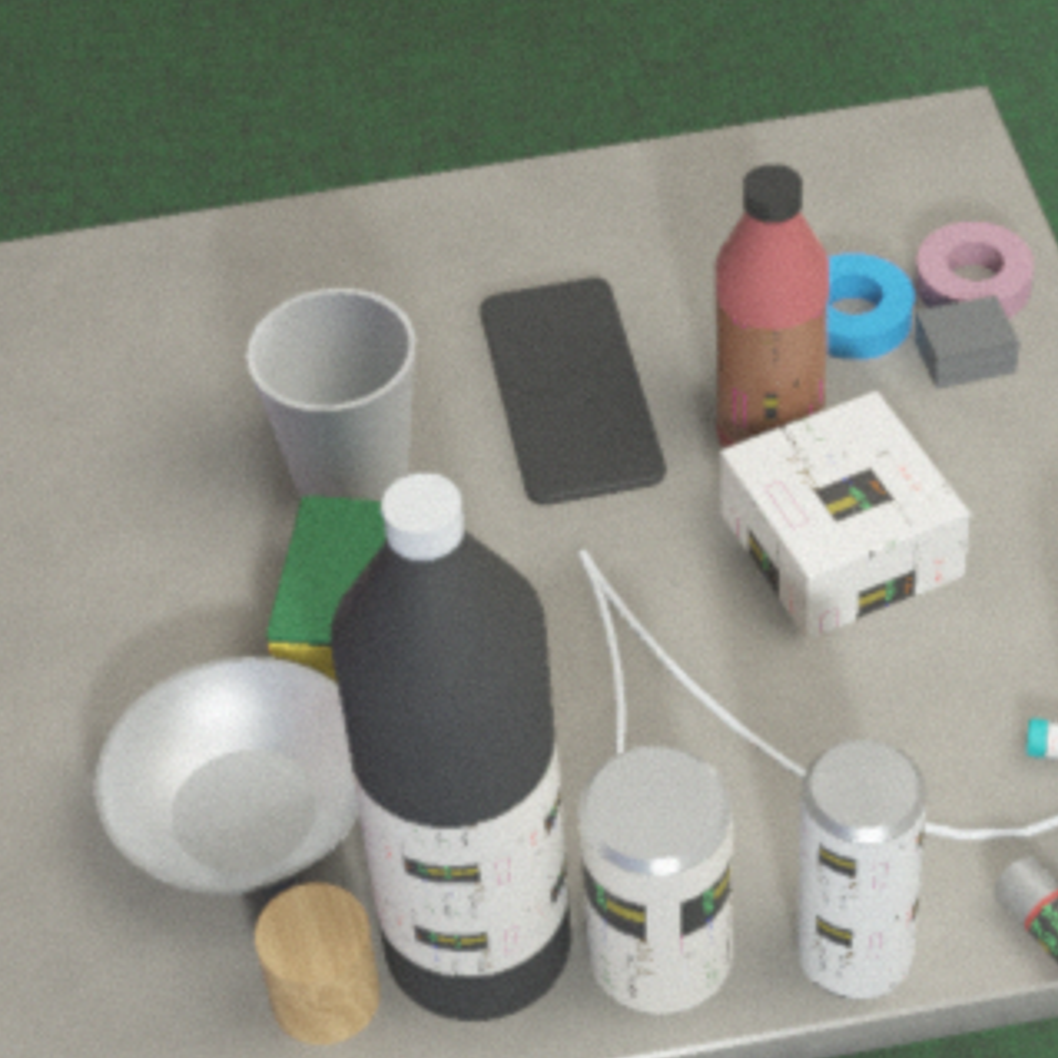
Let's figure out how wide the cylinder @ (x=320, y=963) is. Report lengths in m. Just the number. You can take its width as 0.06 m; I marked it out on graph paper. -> 0.06
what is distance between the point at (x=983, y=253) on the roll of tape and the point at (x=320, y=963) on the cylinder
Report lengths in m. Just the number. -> 0.71
